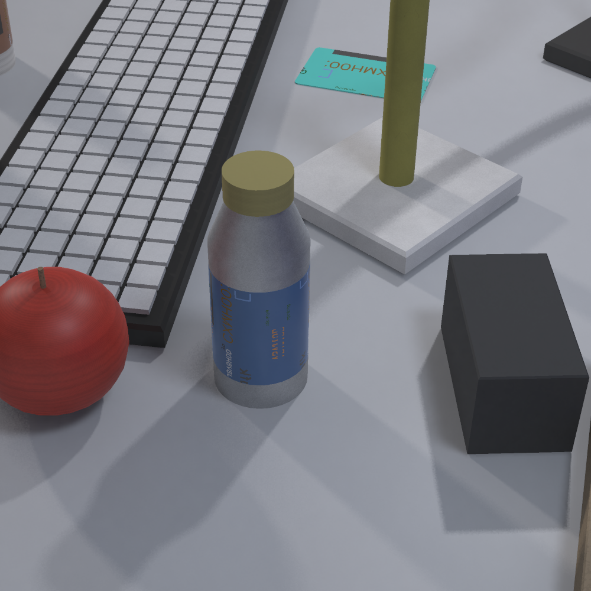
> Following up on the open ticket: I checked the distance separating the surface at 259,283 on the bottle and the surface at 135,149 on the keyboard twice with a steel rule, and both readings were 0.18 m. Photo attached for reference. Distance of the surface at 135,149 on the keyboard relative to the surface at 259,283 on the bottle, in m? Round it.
0.18 m
